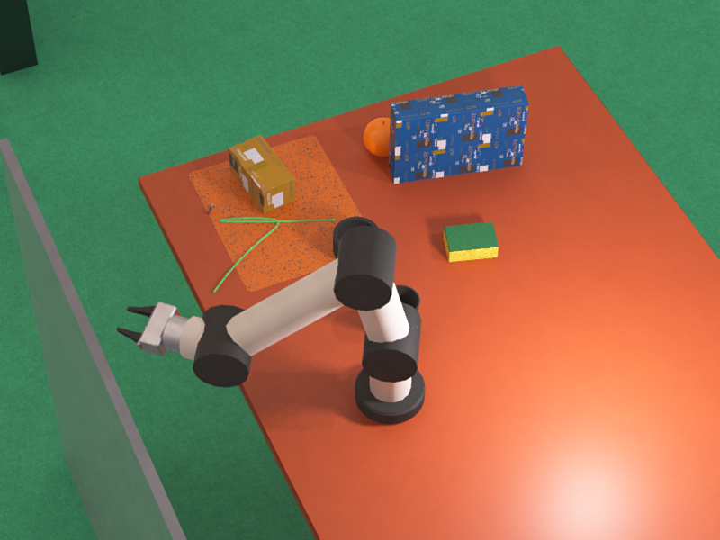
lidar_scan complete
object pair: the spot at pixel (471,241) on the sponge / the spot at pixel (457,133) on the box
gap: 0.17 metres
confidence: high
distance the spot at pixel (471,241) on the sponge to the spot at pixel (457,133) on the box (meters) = 0.17
